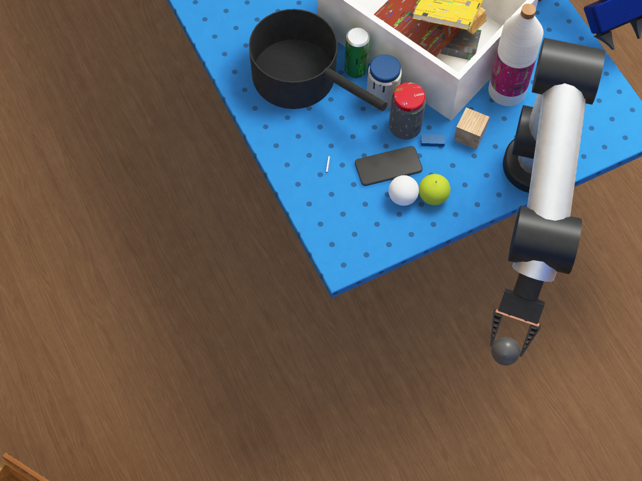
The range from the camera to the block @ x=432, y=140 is 2.88 m.
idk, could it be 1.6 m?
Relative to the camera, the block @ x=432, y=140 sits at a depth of 2.88 m.
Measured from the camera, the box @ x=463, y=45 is 2.97 m away.
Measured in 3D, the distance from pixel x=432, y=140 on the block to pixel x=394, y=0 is 0.36 m.
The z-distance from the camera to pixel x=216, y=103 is 3.68 m.
